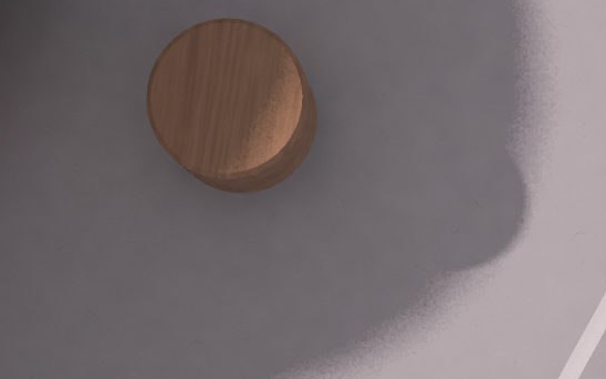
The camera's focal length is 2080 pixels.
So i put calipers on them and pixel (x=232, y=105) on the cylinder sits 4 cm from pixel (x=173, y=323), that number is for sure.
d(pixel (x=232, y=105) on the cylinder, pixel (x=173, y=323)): 4 cm
